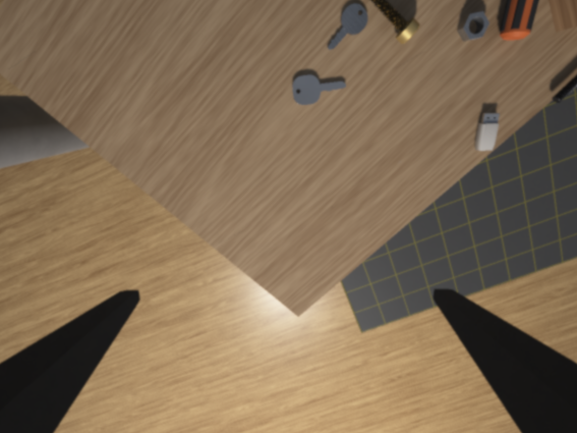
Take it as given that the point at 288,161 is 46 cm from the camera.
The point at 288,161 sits 46 cm from the camera.
